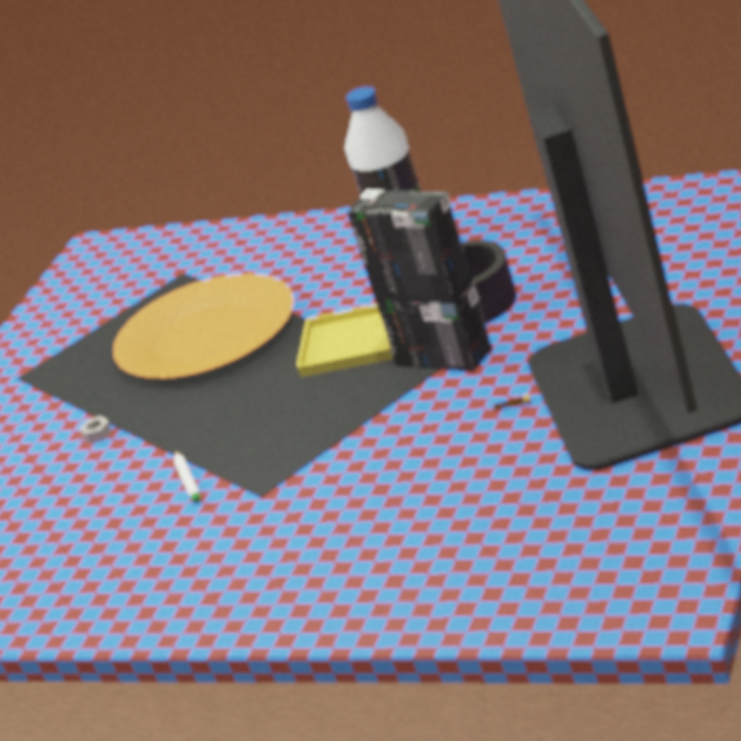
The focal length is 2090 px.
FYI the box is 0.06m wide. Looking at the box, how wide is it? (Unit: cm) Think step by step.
True size ≈ 6.0 cm (your figure)
No estimate is needed, so the answer is 6.0 cm.
